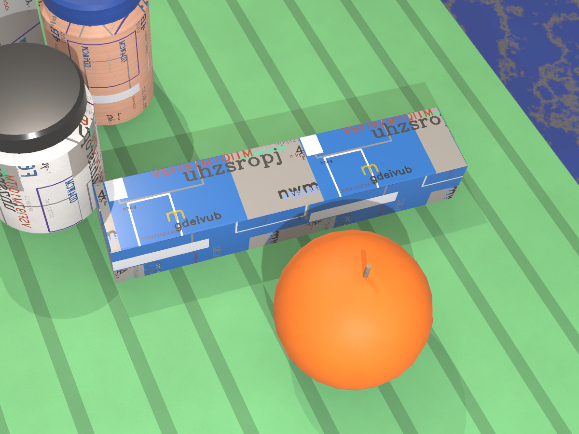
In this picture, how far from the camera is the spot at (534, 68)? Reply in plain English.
Looks like 1610 mm.
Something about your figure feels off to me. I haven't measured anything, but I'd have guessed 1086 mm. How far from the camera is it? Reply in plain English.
The camera is 1610 mm from the spot at (534, 68).
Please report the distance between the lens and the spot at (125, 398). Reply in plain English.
Around 444 mm.
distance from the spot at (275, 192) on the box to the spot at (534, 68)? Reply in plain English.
I get 1260 mm.
